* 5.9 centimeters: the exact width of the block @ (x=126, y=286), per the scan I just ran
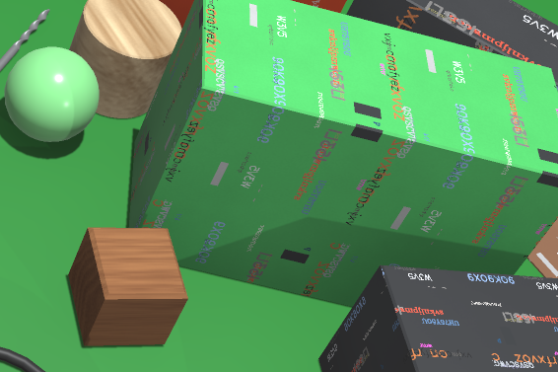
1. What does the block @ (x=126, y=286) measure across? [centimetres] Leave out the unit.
5.9
